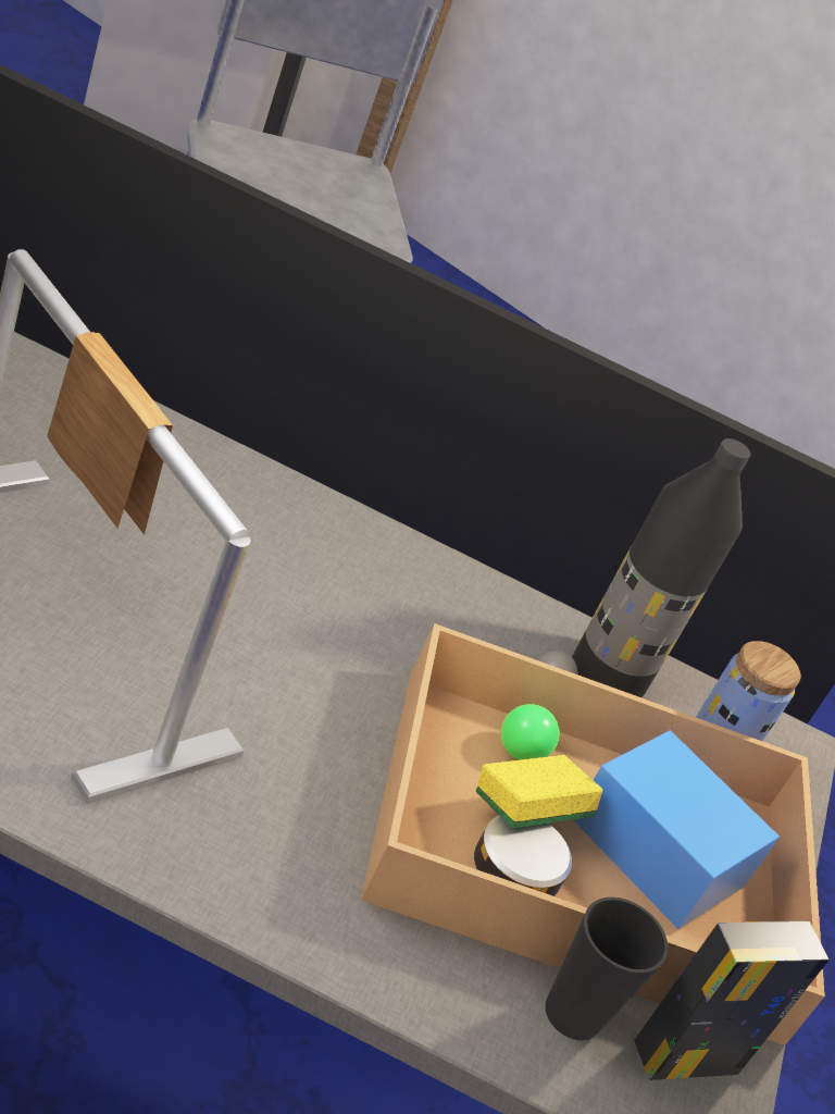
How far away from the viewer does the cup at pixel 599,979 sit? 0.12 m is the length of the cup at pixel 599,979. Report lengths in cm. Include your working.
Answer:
Physical size ≈ 12.0 cm (from the question)
Endpoints: (574, 1038), (640, 906)
Size in the image = √((640 − 574)² + (1038 − 906)²) = 148 px
Focal length ≈ 1670 px
Distance from the camera = focal length × physical size ÷ size in the image = 1670 × 12.0 ÷ 148 = 135.4 cm
